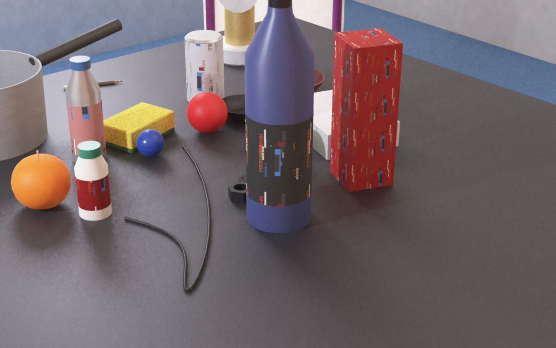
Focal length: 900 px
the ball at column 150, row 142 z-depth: 4.5 ft
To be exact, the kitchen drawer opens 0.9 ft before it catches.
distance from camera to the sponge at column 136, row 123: 4.7 ft
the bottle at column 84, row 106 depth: 4.3 ft
